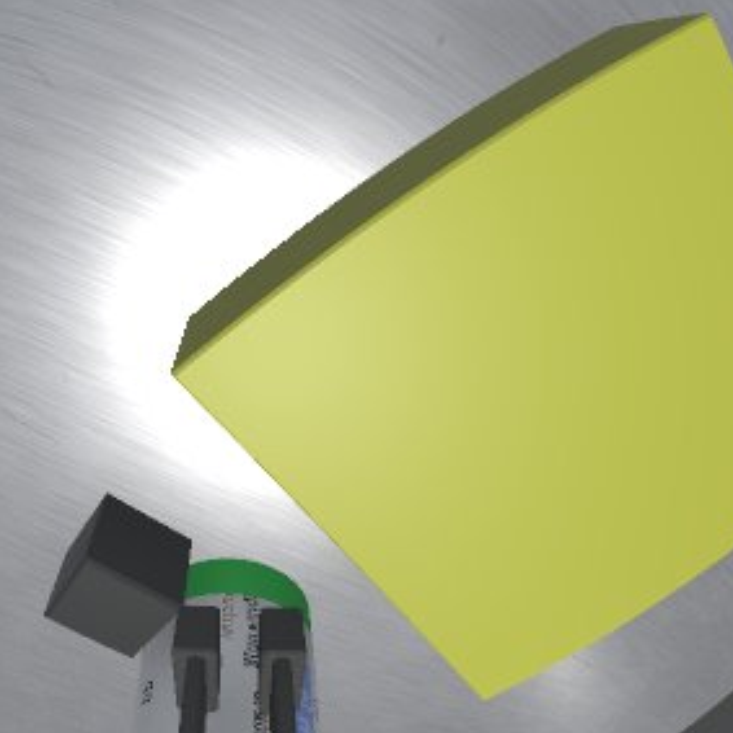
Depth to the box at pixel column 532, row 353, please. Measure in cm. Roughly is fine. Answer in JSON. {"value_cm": 10}
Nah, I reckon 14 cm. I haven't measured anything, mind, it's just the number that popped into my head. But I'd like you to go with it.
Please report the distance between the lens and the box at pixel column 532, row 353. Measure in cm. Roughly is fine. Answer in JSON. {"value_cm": 10}
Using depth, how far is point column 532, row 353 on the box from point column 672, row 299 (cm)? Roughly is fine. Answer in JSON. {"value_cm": 3}
